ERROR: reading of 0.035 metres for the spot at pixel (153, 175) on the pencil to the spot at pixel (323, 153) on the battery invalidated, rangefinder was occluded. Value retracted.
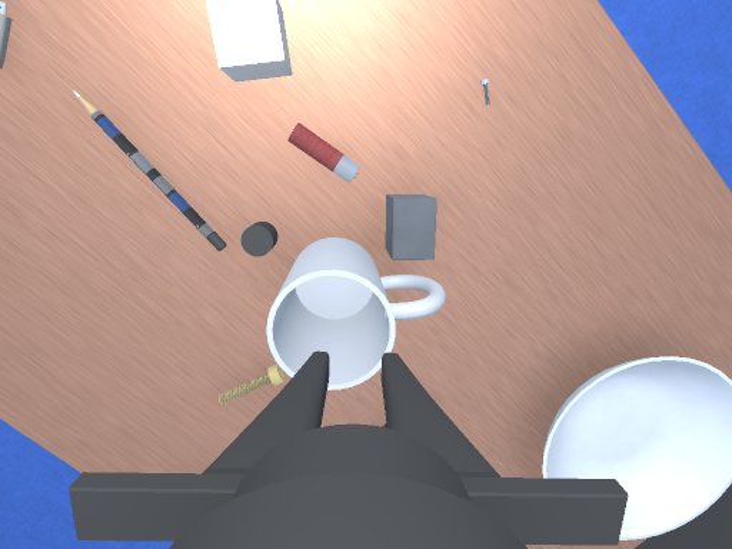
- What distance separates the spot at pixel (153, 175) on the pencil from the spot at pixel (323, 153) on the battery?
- about 0.117 metres
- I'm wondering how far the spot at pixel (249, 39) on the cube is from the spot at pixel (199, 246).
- about 0.142 metres
